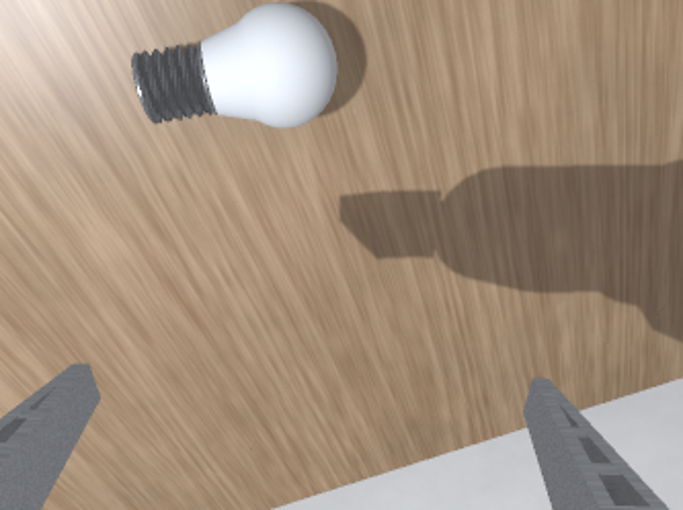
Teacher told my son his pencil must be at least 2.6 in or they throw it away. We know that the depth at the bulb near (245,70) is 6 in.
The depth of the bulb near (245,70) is 6 in.
